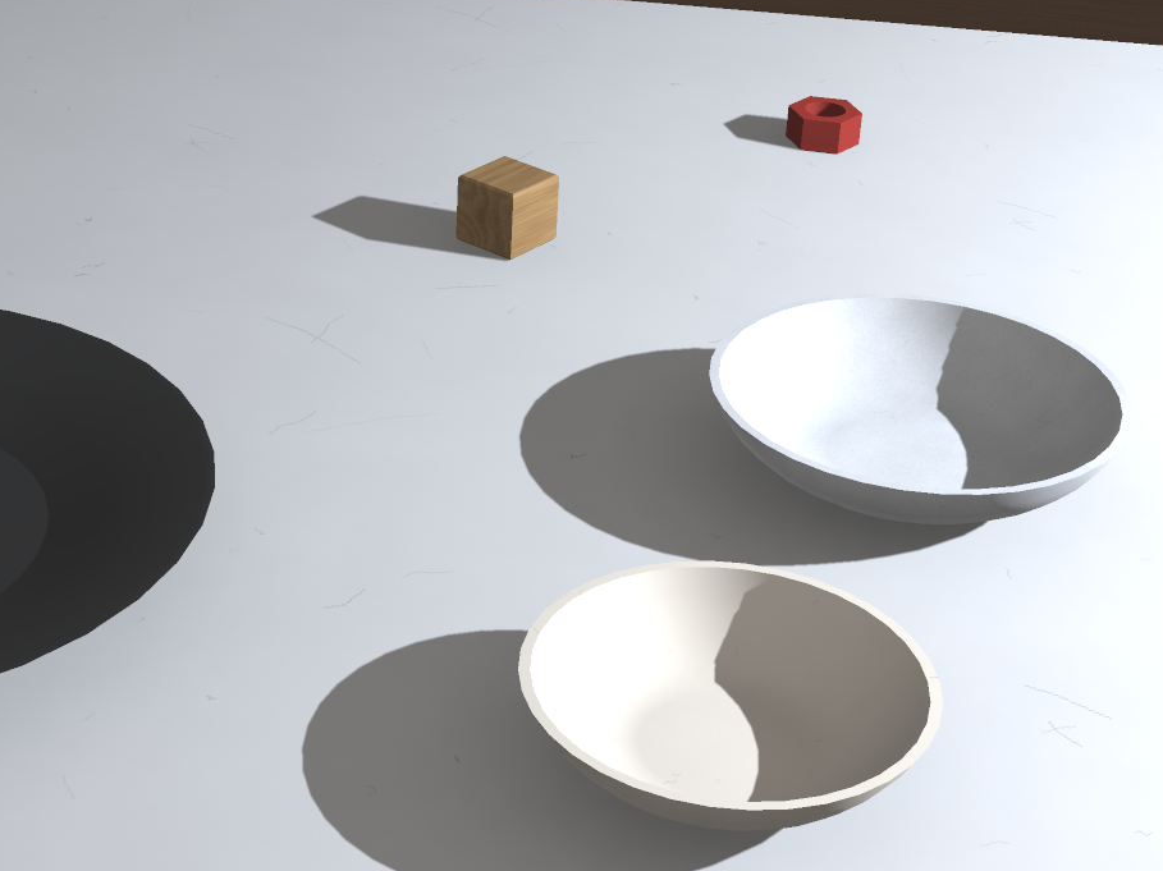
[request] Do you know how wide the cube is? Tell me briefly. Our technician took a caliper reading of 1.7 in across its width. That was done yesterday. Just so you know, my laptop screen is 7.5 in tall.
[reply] 1.7 in wide.
